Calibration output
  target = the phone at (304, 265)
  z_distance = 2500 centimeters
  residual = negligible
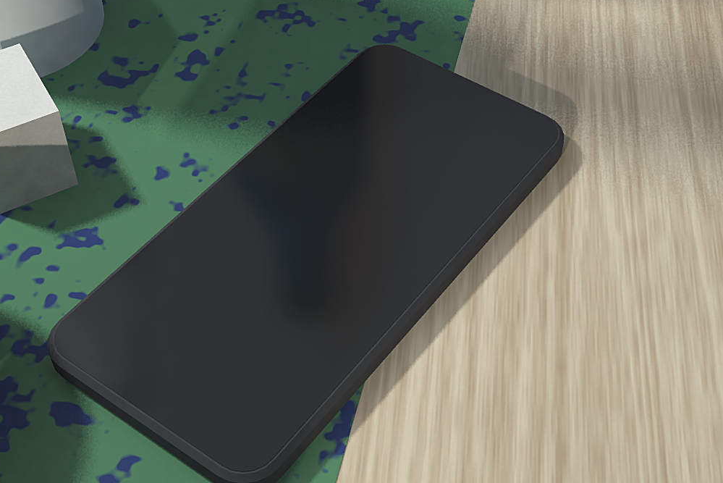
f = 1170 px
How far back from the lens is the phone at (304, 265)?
That 2500 centimeters doesn't fit this picture. I'd estimate 30.4 centimeters.
